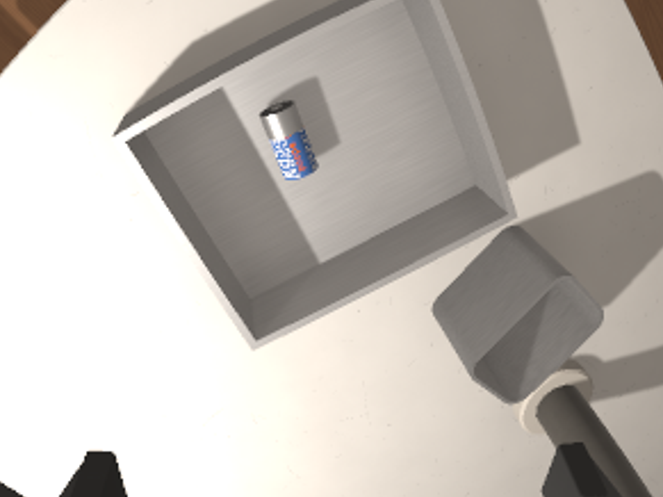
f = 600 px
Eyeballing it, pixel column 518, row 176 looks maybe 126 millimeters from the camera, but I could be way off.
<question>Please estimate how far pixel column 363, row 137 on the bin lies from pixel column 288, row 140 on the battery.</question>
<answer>65 millimeters</answer>
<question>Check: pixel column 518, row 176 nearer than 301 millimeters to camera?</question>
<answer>no</answer>
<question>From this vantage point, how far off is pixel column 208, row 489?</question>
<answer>568 millimeters</answer>
